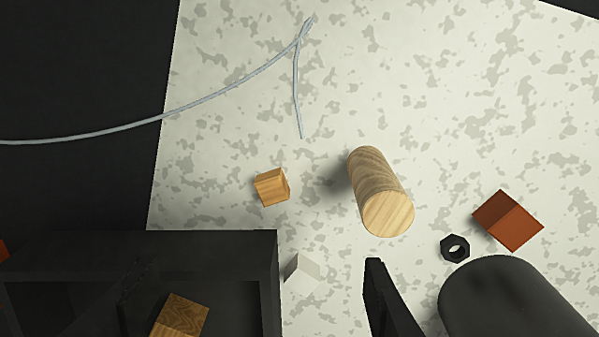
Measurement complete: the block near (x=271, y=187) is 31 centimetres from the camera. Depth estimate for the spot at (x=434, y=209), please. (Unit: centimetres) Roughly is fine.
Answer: 34 centimetres.
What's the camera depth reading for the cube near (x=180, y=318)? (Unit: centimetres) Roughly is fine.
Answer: 35 centimetres.
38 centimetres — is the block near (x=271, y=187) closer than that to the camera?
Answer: Yes.
